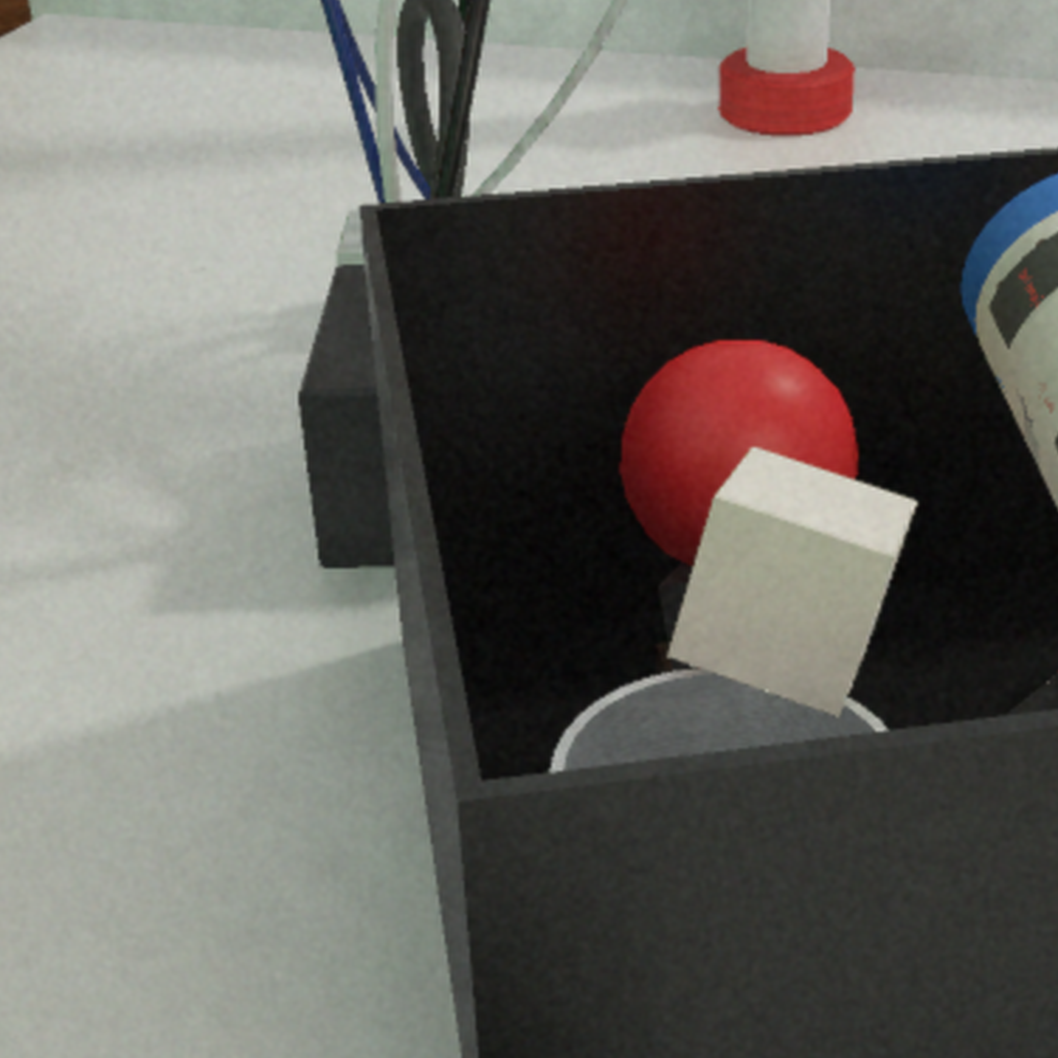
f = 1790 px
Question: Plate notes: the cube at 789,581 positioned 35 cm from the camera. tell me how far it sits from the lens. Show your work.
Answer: Distance from the camera = 35.0 cm (as stated)
Answer: 35.0 cm
